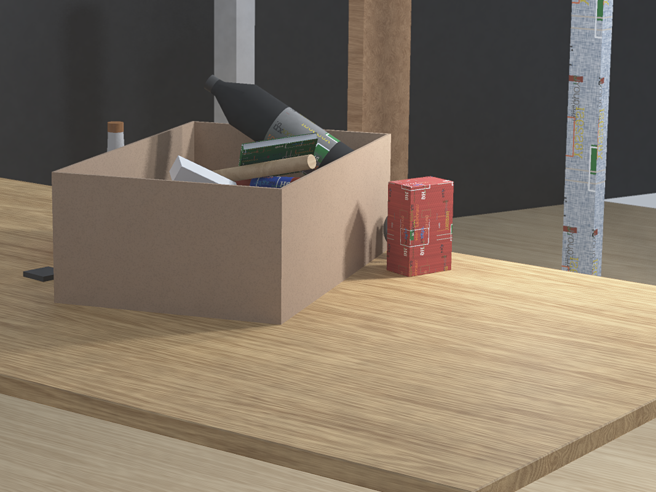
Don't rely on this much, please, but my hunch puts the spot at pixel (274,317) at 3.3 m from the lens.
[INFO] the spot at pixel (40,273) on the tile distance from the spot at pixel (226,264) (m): 0.4
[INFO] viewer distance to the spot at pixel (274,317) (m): 3
